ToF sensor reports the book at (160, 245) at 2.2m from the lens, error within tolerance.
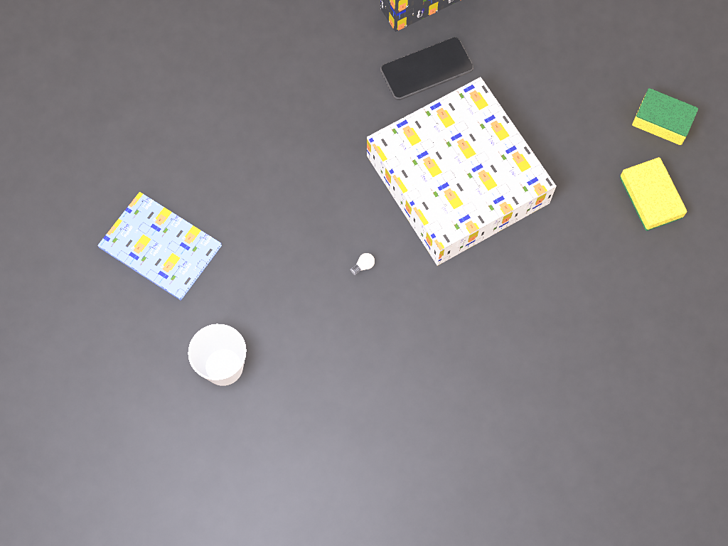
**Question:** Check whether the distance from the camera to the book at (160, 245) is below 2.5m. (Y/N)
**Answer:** Y

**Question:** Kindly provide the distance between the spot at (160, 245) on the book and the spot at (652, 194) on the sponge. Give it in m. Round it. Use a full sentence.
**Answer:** The distance from the spot at (160, 245) on the book to the spot at (652, 194) on the sponge is 0.9m.

